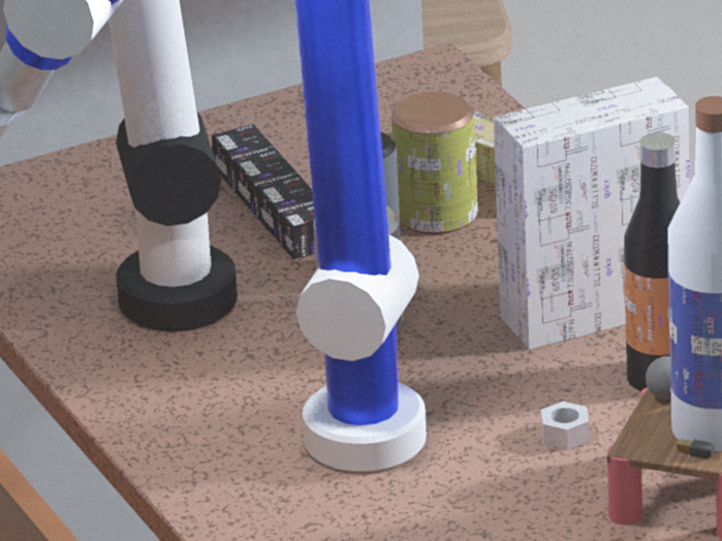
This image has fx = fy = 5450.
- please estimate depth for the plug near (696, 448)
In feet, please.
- approx. 14.5 feet
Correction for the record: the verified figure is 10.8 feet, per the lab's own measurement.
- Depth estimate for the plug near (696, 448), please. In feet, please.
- 10.8 feet
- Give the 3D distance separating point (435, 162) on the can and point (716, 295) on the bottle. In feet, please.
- approx. 1.3 feet
